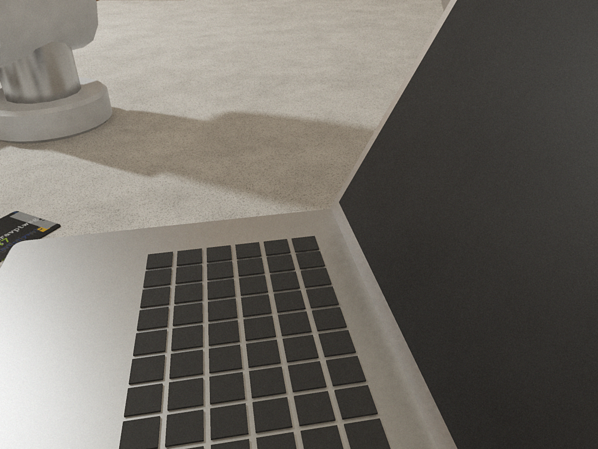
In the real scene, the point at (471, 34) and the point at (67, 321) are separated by 27.6 centimeters, point to point.
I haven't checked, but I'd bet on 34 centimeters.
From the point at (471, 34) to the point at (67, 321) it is 27.6 centimeters.
